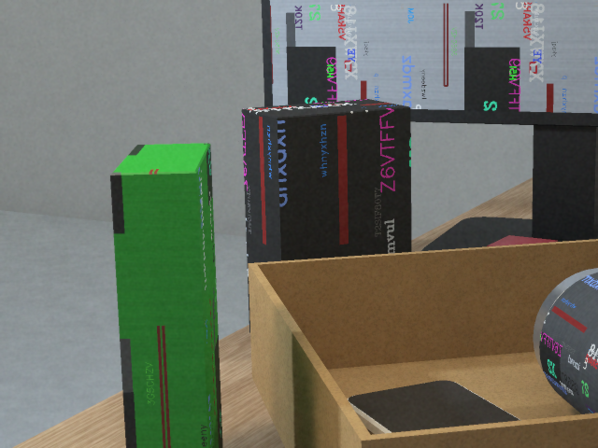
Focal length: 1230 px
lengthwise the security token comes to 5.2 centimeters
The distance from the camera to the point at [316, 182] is 80.7 centimeters.
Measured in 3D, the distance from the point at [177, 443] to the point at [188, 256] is 8.7 centimeters.
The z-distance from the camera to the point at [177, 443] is 55.2 centimeters.
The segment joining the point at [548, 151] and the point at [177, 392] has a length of 62.2 centimeters.
